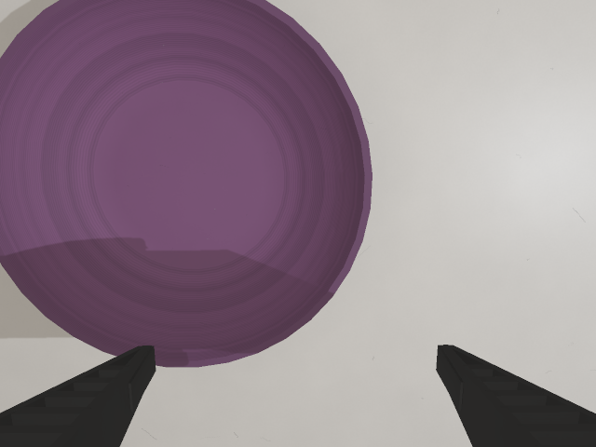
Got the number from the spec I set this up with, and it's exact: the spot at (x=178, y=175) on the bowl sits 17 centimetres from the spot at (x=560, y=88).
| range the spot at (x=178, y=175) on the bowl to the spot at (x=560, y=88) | 17 centimetres. |
